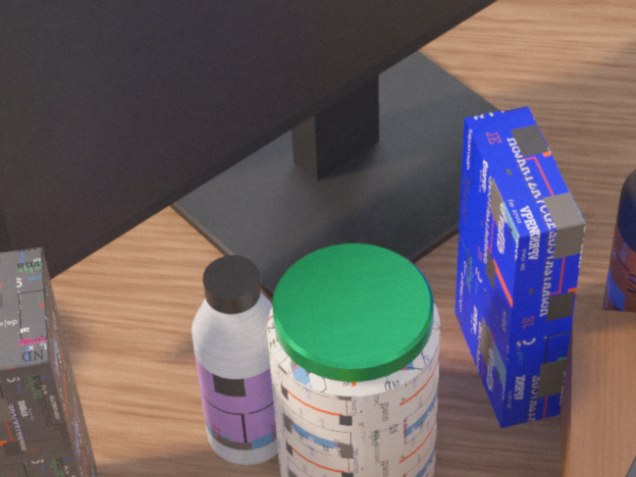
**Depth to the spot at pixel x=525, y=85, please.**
The depth is 114 cm.

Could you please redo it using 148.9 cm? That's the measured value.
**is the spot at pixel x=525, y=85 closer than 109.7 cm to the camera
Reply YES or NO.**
NO

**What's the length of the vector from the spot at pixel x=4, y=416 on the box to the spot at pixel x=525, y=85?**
I get 66.5 cm.

